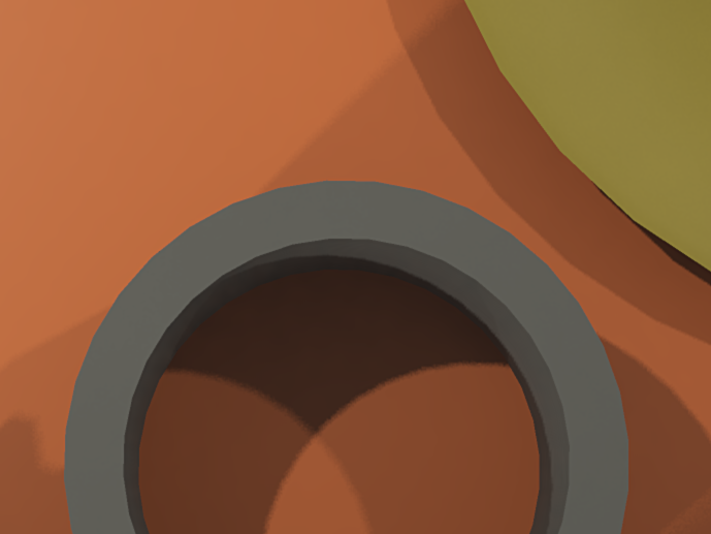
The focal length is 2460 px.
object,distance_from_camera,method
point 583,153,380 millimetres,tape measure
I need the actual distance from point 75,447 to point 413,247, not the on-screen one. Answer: 56 millimetres
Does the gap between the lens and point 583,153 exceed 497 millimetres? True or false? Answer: false
